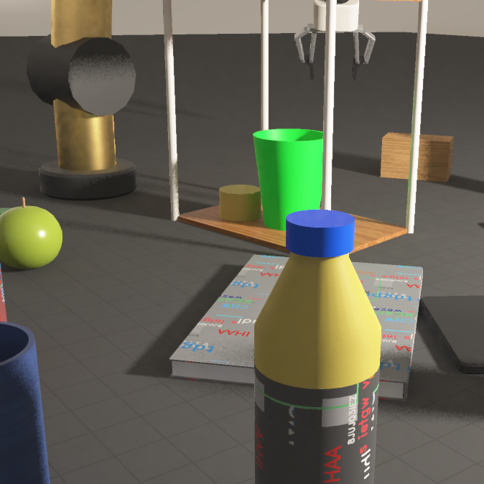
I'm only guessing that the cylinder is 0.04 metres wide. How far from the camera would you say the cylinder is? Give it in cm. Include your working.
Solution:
Real size: about 4.9 cm
Edge pixels: (219, 202), (261, 202)
Size in the image = 261 - 219 = 42 px
Focal length: about 780 px
Distance from the camera = focal length * real size / size in the image = 780 * 4.9 / 42 = 91.0 cm
